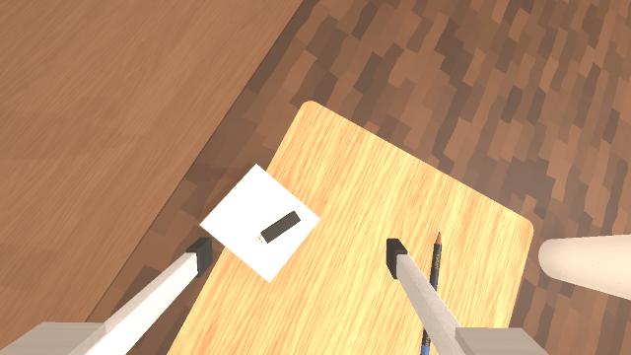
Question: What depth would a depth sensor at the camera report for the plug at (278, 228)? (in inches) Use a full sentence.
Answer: The scene depth at the plug at (278, 228) is 11.6in.

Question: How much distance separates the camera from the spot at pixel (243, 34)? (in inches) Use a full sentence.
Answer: The distance between the lens and the spot at pixel (243, 34) is 46.6in.

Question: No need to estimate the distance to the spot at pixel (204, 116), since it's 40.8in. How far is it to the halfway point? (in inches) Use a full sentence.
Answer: Going by the figure you gave, it's 20.4in.

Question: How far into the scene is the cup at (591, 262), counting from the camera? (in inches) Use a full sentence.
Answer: Seen from the camera, the cup at (591, 262) lies at a depth of 11.9in.

